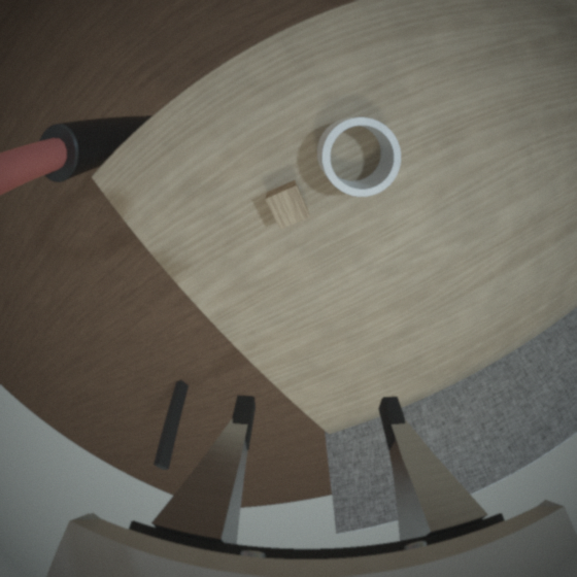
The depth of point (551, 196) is 34.1 centimetres.
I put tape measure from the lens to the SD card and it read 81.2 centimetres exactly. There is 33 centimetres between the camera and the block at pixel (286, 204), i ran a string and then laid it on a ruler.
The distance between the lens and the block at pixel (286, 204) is 33 centimetres.
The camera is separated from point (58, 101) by 86.9 centimetres.
